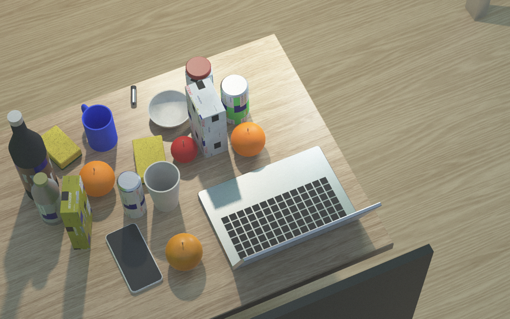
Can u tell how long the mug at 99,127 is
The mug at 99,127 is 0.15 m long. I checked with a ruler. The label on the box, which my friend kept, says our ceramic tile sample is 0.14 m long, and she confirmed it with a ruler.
0.15 m.
